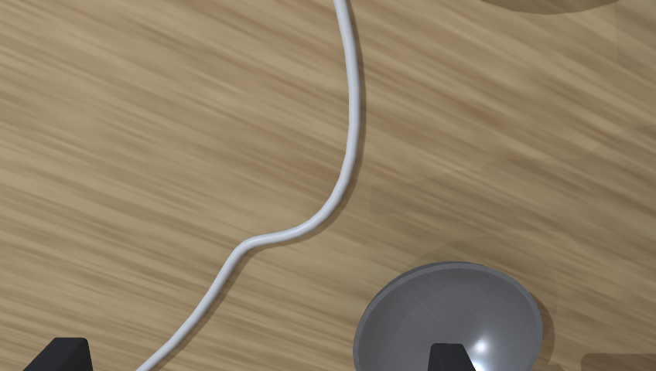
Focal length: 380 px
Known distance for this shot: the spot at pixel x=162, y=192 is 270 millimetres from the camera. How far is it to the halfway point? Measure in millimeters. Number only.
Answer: 135
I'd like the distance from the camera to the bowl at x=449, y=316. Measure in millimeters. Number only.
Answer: 305
